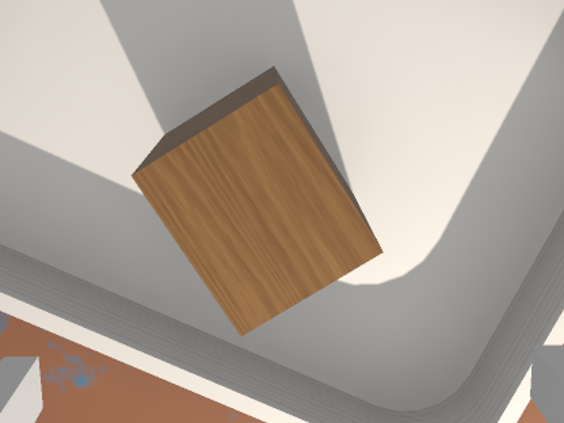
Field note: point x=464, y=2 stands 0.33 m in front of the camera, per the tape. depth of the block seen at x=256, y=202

Measured from the camera, the block seen at x=256, y=202 is 0.26 m away.

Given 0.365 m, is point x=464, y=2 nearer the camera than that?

Yes.

